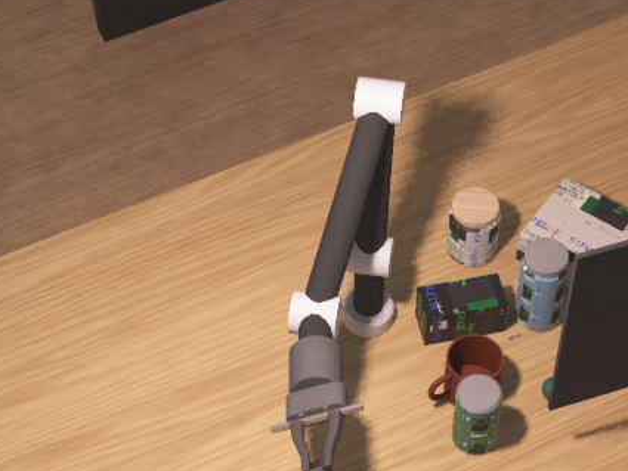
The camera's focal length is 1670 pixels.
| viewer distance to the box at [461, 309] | 2.51 m. |
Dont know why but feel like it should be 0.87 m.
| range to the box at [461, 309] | 2.51 m. |
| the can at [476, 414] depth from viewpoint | 2.35 m. |
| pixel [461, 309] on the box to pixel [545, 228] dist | 0.21 m. |
